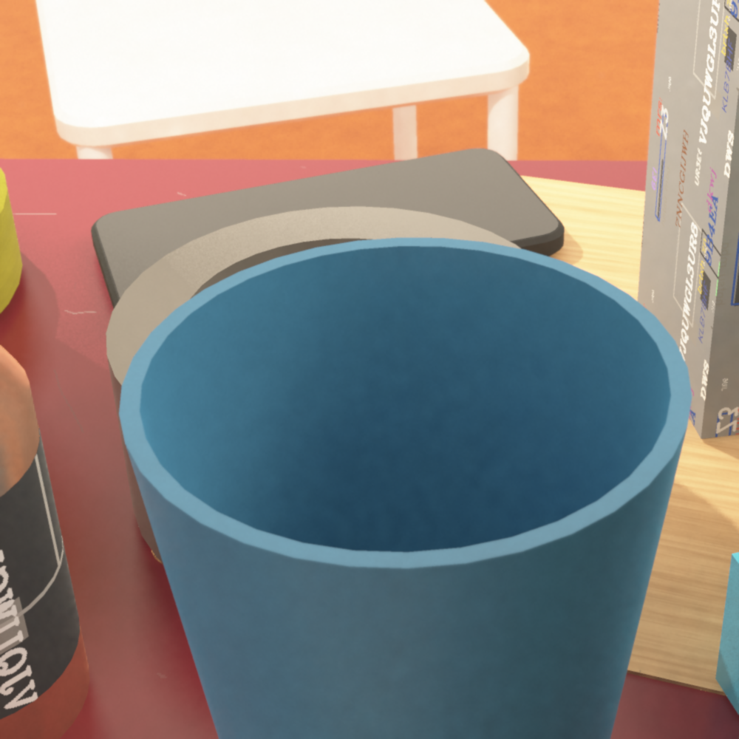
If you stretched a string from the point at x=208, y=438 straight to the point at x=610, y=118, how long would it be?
2133 mm
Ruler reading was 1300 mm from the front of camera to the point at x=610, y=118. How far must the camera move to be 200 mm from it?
1100 mm
